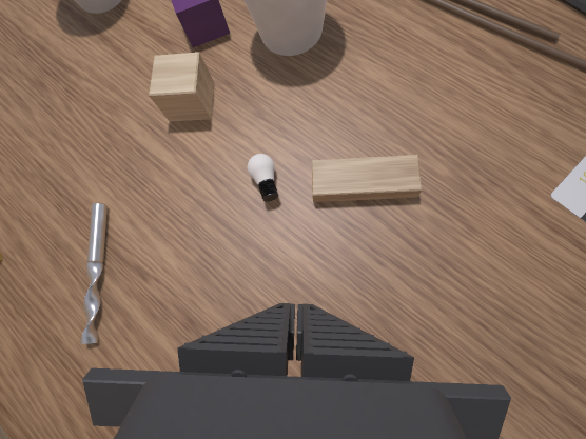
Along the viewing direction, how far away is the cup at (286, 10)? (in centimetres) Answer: I'd estimate 27.6 centimetres.
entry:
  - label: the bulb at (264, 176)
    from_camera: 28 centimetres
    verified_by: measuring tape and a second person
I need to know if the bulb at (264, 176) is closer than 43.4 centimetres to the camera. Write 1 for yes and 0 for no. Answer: 1
